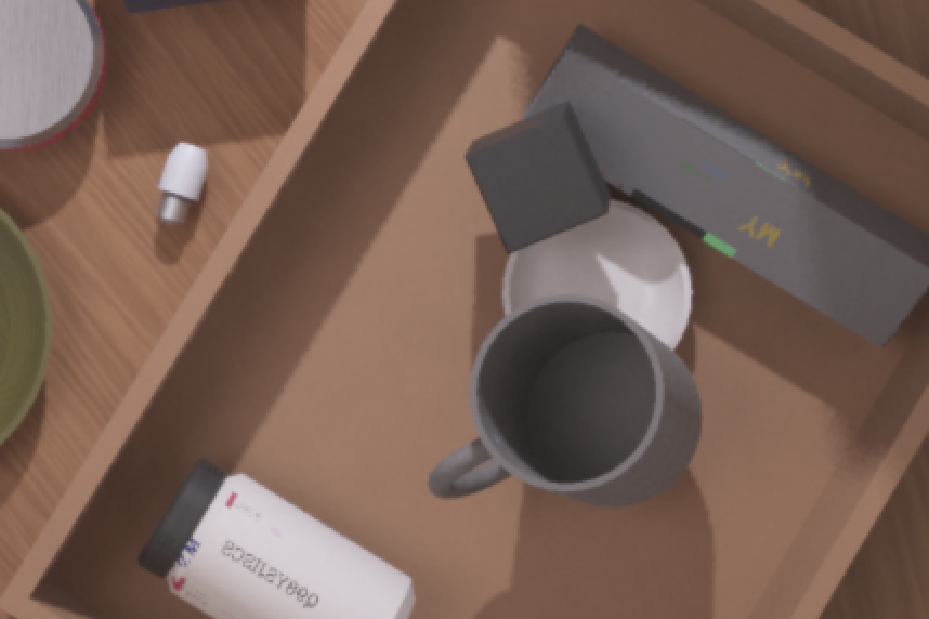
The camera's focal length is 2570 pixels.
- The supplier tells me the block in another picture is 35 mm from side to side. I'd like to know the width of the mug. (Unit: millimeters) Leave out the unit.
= 100
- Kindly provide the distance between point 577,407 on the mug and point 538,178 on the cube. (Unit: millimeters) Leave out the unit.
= 114
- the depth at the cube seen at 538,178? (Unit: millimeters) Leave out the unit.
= 1094
